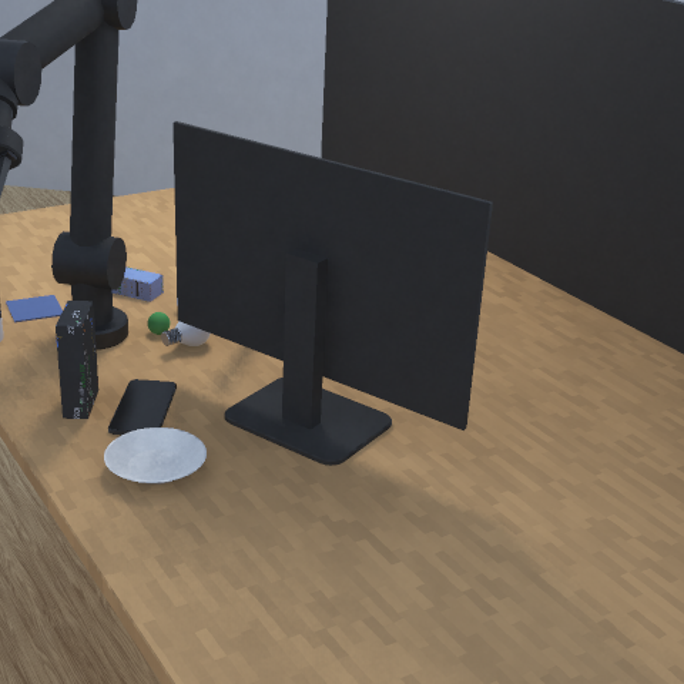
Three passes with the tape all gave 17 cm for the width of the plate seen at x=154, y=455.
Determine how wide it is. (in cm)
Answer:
17 cm
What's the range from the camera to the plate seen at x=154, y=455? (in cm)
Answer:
around 186 cm
